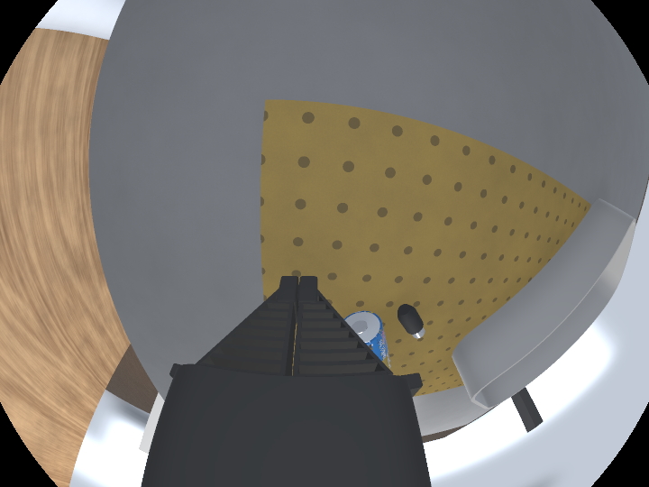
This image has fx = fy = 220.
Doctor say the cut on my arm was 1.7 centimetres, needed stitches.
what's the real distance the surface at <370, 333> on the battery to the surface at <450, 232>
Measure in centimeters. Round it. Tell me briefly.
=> roughly 9 centimetres
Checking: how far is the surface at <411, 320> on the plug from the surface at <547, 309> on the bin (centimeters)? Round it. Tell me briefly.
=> Just about 16 centimetres.
